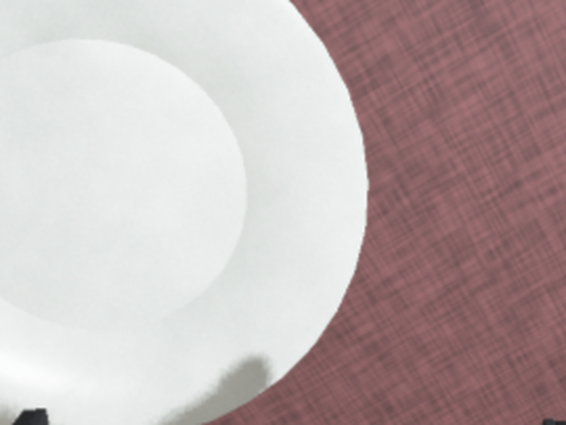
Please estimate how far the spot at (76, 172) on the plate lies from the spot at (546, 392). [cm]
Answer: 18.3
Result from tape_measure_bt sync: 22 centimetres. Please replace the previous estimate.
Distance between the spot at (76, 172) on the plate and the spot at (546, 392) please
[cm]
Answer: 22
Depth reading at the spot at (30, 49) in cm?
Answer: 29.6
